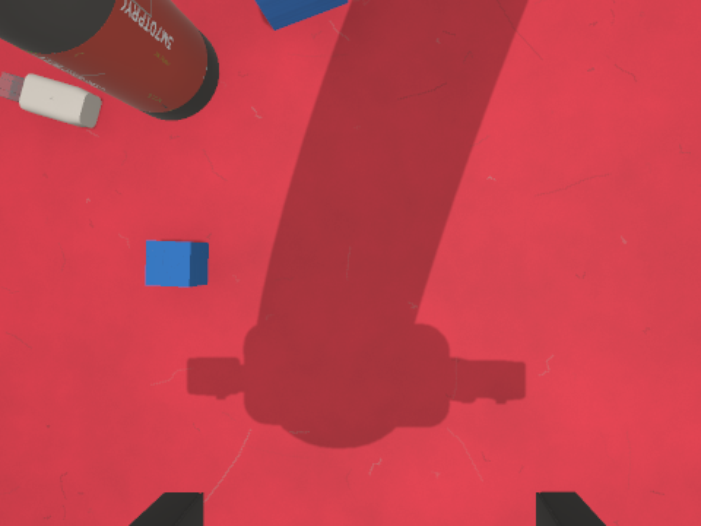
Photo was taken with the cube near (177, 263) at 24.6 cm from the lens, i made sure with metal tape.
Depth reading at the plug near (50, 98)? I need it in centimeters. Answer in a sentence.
It's 25.9 cm away.
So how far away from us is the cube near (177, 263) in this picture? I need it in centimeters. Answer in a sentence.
The answer is 24.6 cm.
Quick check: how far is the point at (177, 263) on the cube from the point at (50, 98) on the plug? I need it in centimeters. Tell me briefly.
Straight line: 10.2 cm.
